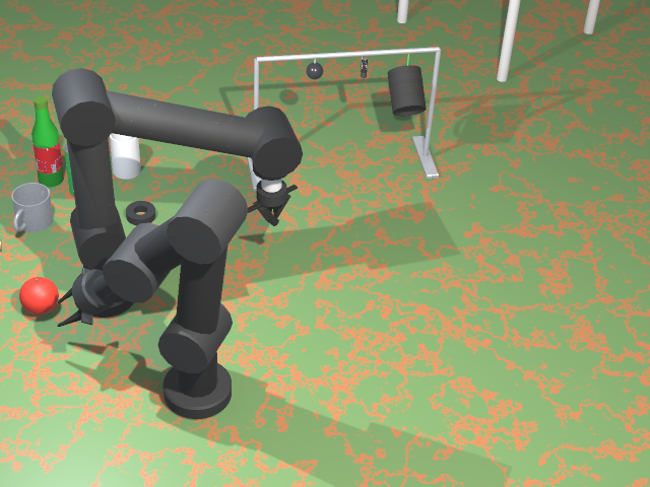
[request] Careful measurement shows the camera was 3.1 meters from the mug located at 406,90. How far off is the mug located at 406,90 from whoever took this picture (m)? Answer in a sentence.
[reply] The depth is 3.1 meters.
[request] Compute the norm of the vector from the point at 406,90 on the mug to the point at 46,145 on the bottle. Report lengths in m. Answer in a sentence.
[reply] I get 0.92 meters.
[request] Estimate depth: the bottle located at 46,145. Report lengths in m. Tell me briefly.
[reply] 3.08 meters from the camera.
